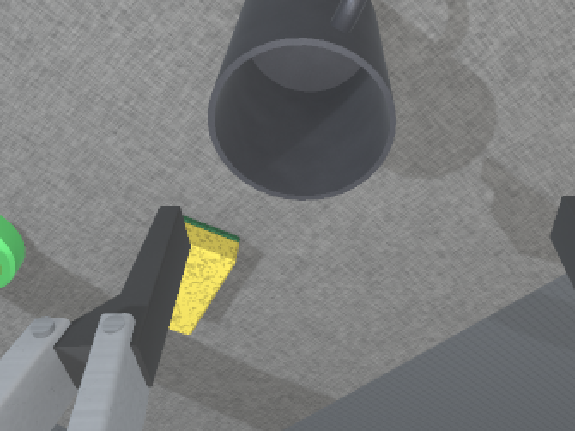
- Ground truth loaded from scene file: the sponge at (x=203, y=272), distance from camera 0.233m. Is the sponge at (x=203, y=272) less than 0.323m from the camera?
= Yes
